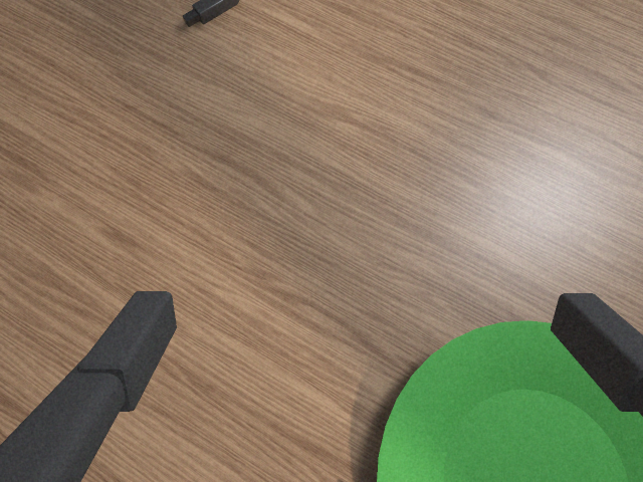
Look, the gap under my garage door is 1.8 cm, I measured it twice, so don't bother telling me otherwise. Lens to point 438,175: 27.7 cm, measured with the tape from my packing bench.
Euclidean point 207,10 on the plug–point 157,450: 29.2 cm
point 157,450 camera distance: 23.1 cm
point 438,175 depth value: 27.7 cm
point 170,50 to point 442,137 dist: 20.5 cm
